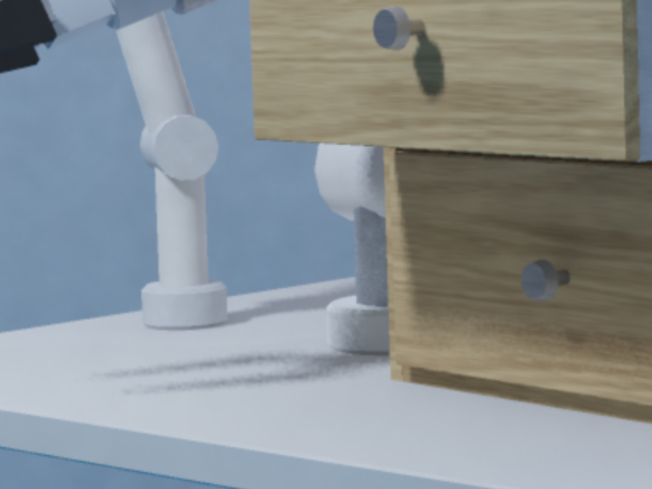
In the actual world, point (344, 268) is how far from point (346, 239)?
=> 0.05 meters
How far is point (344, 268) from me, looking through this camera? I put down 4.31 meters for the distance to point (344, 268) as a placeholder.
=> 4.28 meters
